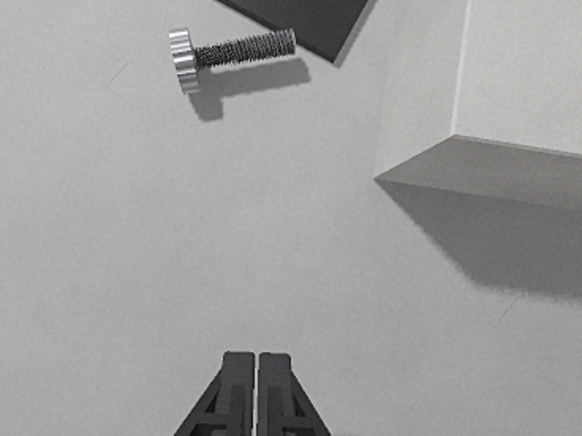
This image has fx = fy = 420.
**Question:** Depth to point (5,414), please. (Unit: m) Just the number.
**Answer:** 0.153

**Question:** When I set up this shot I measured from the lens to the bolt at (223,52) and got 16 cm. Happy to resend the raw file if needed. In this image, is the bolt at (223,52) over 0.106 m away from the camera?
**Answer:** yes

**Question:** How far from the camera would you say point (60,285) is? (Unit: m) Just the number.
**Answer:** 0.162

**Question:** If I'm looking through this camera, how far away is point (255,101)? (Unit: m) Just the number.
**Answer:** 0.176

